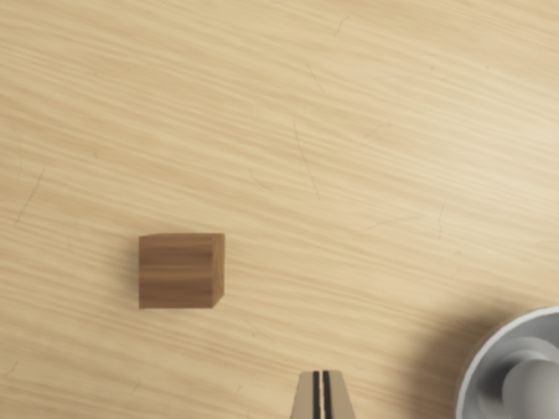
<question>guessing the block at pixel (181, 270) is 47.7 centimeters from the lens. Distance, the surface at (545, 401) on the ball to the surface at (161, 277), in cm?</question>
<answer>20.7cm</answer>
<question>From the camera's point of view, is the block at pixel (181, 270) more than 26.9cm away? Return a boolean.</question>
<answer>false</answer>
